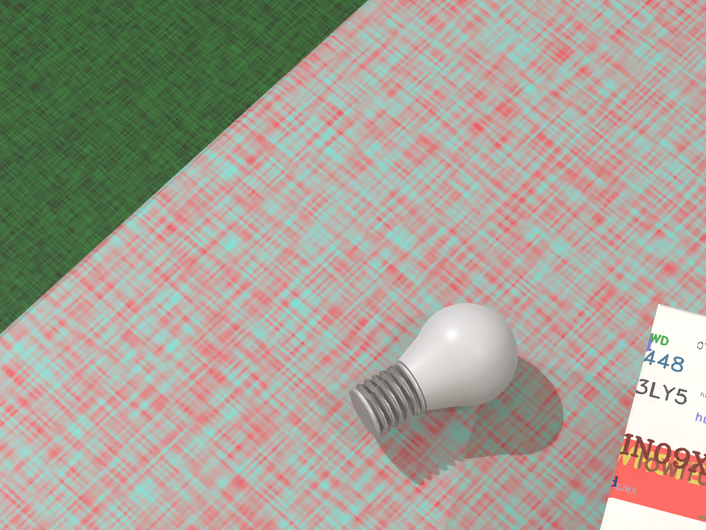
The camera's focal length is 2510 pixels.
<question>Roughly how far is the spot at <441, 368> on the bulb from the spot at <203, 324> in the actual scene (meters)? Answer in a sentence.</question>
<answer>My estimate is 0.067 metres.</answer>
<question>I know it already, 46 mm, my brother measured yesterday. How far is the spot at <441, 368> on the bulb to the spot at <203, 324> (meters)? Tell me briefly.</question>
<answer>0.046 metres</answer>
